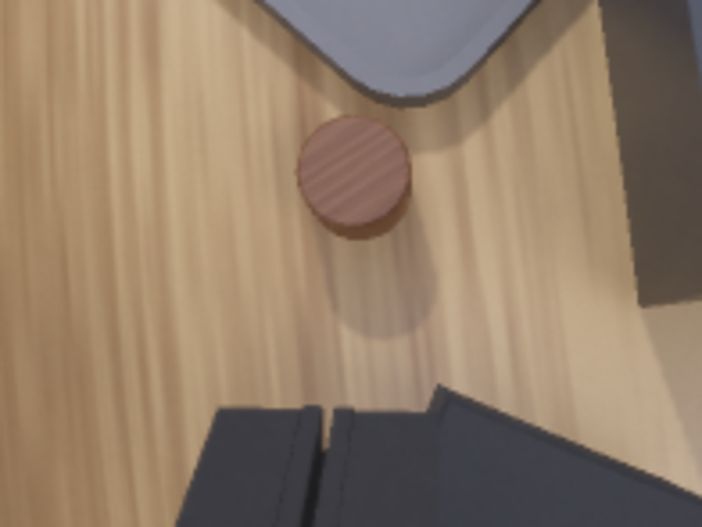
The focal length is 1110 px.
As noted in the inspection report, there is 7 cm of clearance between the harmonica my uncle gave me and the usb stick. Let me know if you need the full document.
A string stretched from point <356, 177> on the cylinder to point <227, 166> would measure 3.4 cm.
